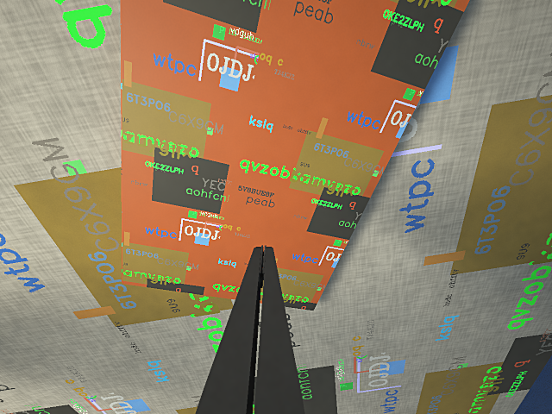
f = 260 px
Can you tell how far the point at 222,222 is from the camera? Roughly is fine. 0.19 m
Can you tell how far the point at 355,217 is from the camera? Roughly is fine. 0.2 m
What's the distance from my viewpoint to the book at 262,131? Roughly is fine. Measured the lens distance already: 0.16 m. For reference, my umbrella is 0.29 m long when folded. 0.16 m
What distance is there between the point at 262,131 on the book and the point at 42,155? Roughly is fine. 0.15 m
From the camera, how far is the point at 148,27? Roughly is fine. 0.13 m
